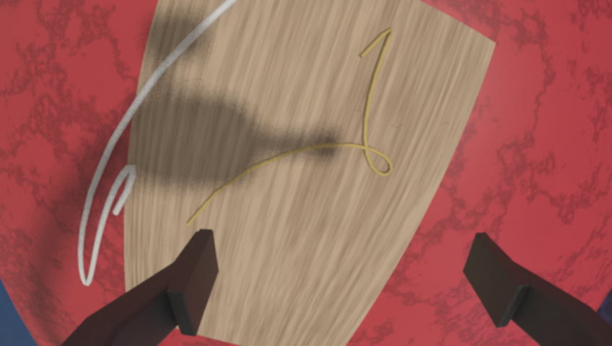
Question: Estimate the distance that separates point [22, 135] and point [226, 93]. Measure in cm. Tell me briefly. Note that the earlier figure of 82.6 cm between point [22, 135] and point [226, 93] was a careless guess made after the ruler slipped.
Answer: About 23.2 cm.

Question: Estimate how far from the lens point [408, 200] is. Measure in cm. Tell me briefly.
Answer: About 26 cm.

